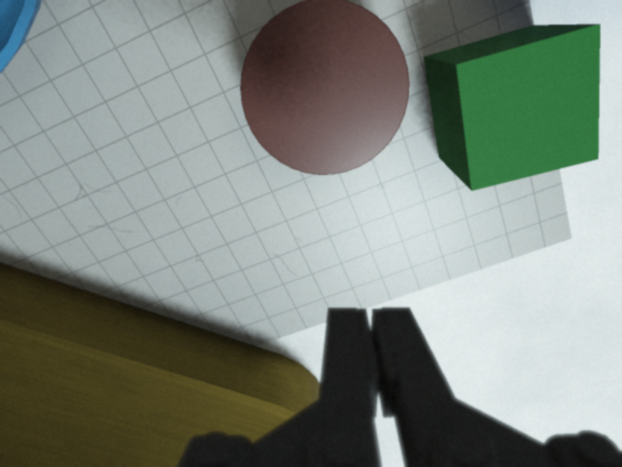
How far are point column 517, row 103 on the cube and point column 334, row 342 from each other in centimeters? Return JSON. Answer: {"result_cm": 10.9}
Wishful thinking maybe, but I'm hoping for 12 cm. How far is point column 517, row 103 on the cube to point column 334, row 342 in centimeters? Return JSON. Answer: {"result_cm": 10.9}
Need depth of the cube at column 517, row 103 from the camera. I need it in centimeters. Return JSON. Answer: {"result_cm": 13.8}
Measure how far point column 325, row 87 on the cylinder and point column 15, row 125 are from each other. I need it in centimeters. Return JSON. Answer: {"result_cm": 13.8}
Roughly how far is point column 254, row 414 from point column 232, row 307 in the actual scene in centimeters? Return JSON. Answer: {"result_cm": 7.5}
